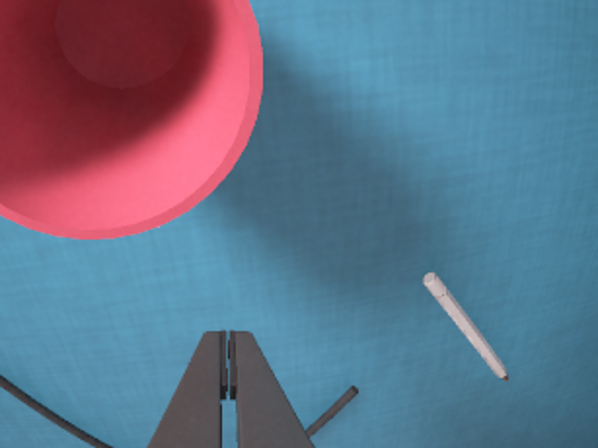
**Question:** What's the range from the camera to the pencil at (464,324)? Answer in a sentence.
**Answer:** The pencil at (464,324) sits 28.9 cm from the camera.

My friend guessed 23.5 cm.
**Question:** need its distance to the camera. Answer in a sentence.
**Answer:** Seen from the camera, the pencil at (464,324) lies at a depth of 28.9 cm.

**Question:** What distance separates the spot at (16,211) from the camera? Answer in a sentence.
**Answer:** The camera is separated from the spot at (16,211) by 11 cm.

